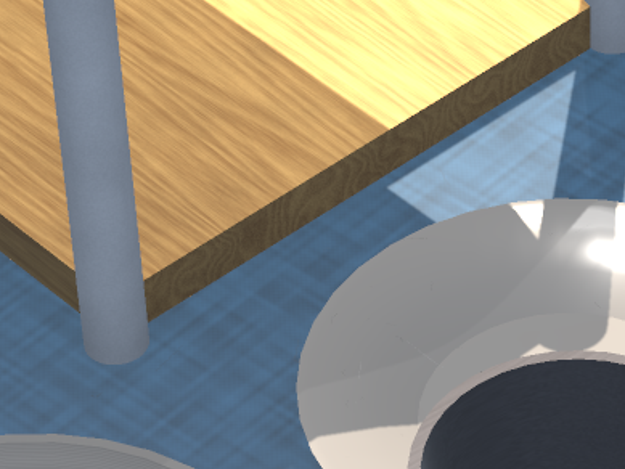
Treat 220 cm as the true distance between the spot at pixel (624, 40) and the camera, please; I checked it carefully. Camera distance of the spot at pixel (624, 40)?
220 cm.
